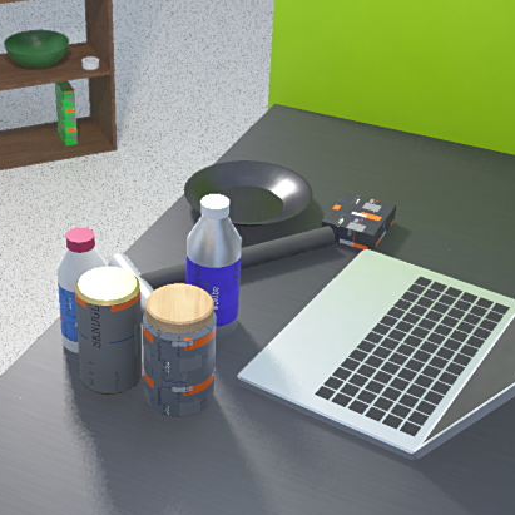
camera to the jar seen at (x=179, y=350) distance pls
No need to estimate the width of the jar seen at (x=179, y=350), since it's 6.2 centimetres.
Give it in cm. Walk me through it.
Actual span ≈ 6.2 cm (given)
Endpoints: (143, 350), (214, 350)
Apparent span = 214 − 143 = 71 px
Focal length ≈ 1060 px
Depth = focal length × actual span / apparent span = 1060 × 6.2 / 71 = 92.6 cm
